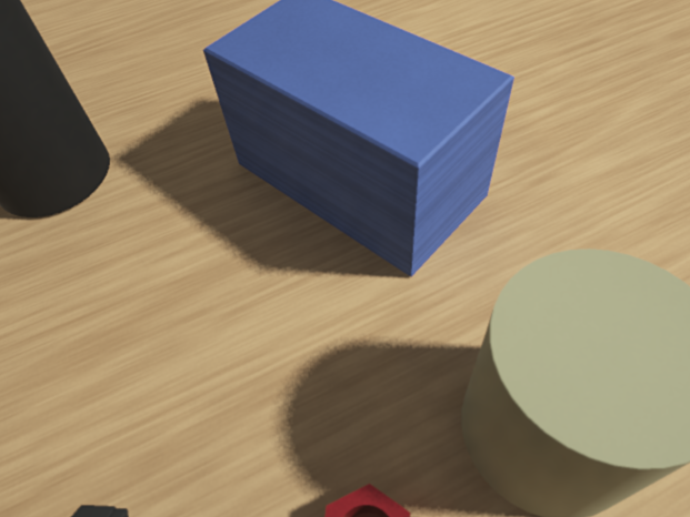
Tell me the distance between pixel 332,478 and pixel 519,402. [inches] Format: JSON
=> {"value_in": 2}
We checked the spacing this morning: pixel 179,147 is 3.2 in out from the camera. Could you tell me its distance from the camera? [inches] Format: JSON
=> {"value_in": 3.2}
